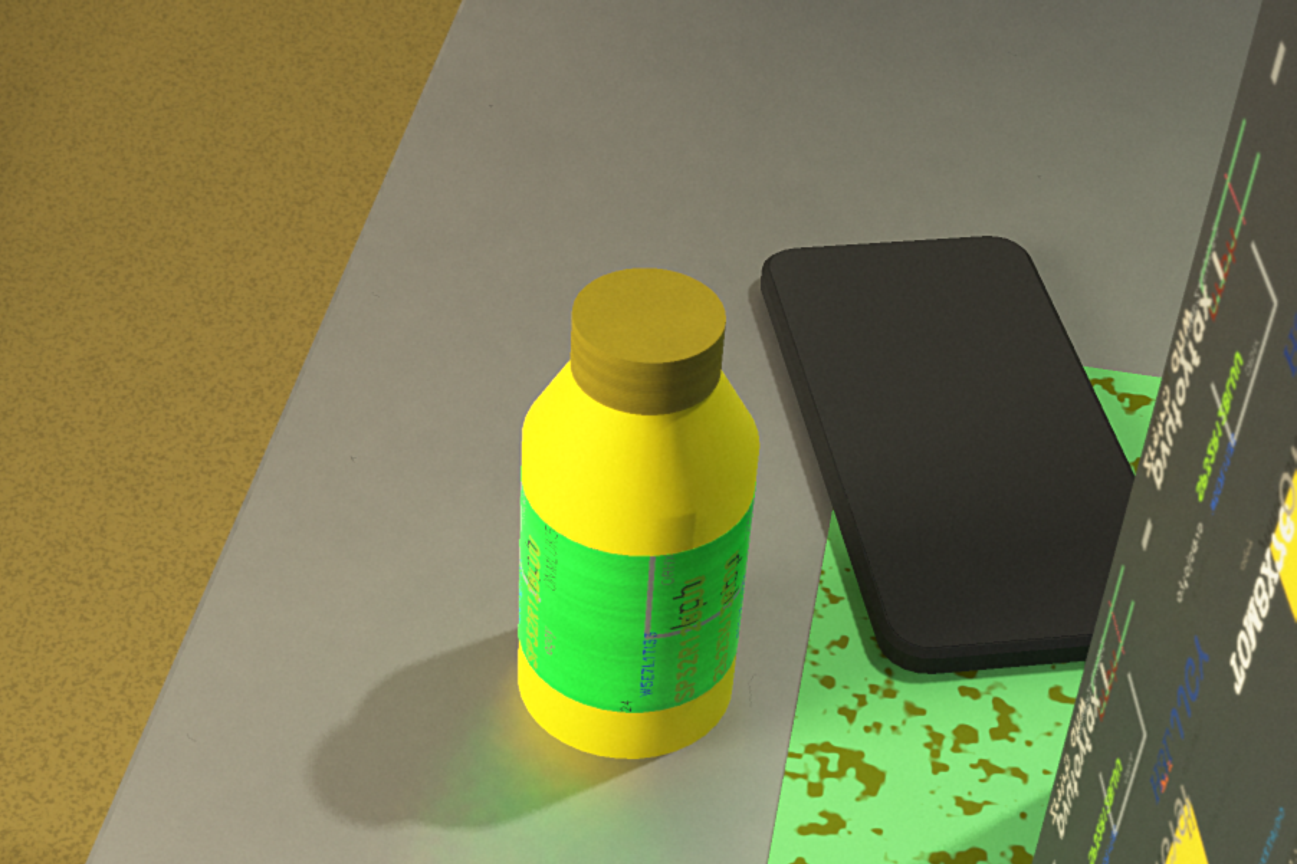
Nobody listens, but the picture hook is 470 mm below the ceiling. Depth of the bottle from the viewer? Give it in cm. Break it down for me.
True span ≈ 4.7 cm
Edge pixels: (521, 509), (751, 516)
Span in the image = √((751 - 521)² + (516 - 509)²) = 230 px
Focal length ≈ 2290 px
Distance = focal length × true span / span in the image = 2290 × 4.7 / 230 = 46.8 cm
